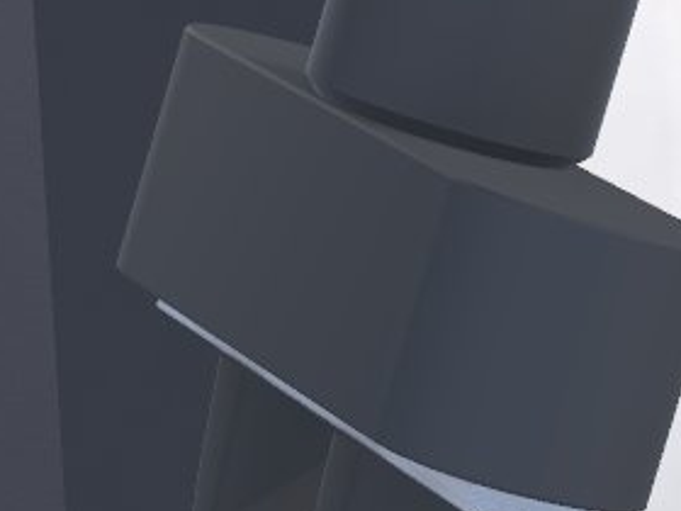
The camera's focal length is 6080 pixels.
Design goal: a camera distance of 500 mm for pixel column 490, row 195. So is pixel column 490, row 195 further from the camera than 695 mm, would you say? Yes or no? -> yes
